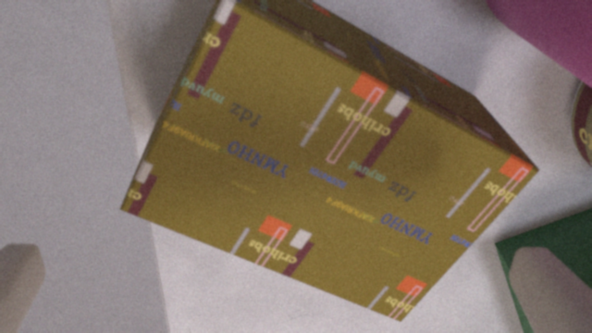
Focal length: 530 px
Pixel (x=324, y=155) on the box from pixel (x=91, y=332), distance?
136.4 cm or so.

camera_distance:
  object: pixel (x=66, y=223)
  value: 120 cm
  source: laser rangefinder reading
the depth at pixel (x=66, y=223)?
I'll go with the given 120 cm.

